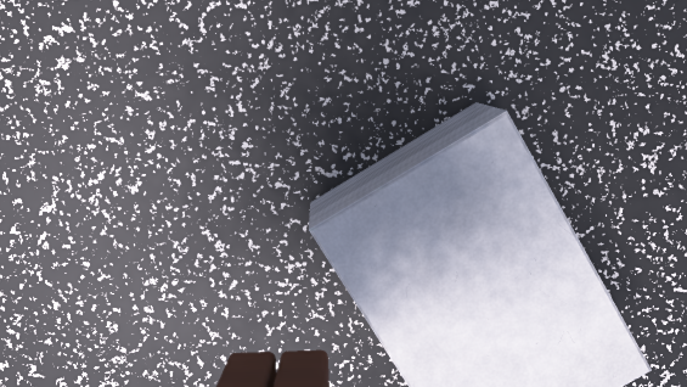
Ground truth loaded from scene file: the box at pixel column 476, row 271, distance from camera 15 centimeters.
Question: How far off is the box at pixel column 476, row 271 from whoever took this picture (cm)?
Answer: 15 centimeters.

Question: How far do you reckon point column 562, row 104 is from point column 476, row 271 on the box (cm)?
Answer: 5.4 centimeters.

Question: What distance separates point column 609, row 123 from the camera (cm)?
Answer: 17.5 centimeters.

